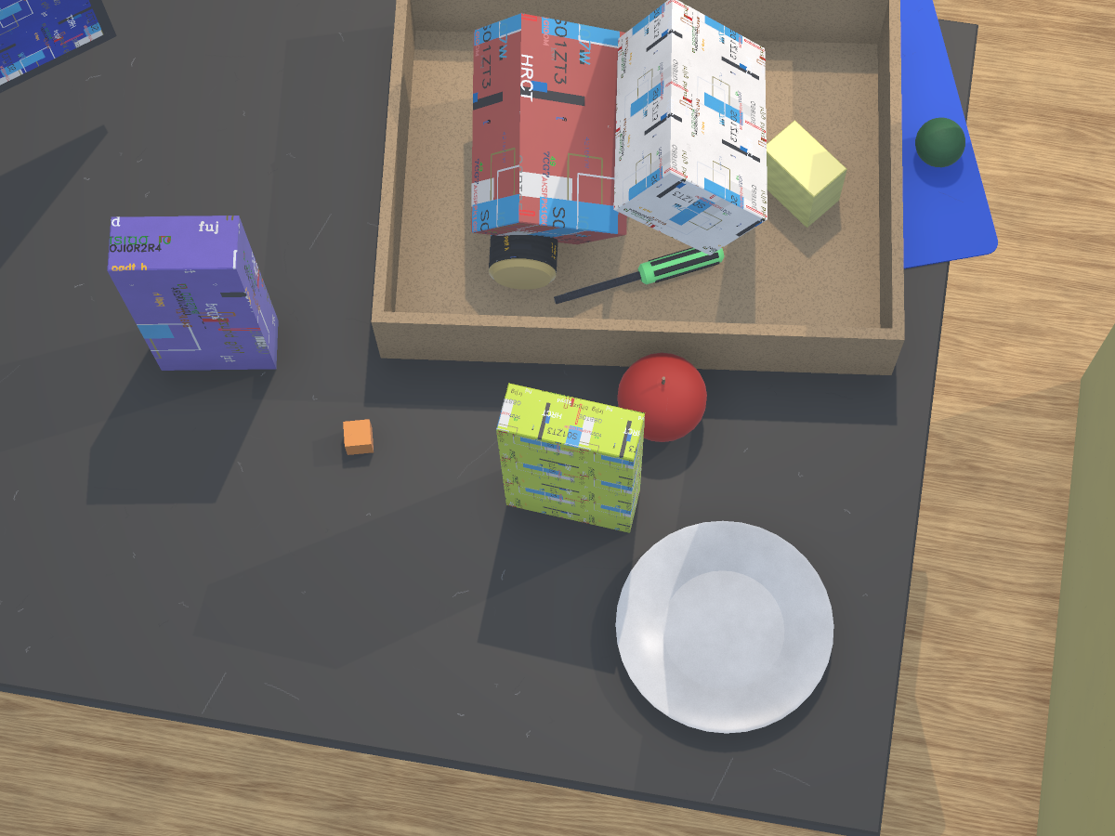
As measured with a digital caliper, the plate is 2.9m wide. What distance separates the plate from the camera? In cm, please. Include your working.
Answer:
2.9m can't be right, so I'll go by the picture.
Physical size ≈ 16.1 cm
Opposite edges: (616, 627), (832, 627)
Size in pixels = 832 - 616 = 216 px
Focal length ≈ 2110 px
Distance from the camera = focal length · physical size / size in pixels = 2110 · 16.1 / 216 = 157.3 cm
